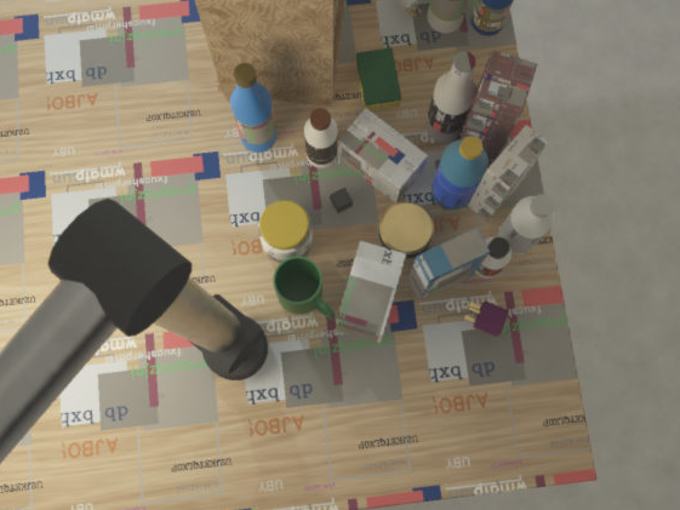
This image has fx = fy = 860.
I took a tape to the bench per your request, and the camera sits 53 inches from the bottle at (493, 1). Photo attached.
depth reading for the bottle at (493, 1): 53 inches
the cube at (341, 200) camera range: 53.1 inches
